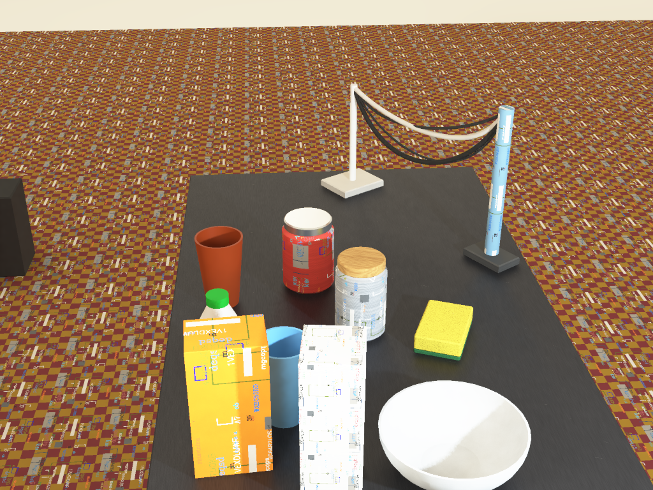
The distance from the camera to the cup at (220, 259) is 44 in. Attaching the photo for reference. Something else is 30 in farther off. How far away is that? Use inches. 74 in
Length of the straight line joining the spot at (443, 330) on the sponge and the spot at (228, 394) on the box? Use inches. 13.3 in
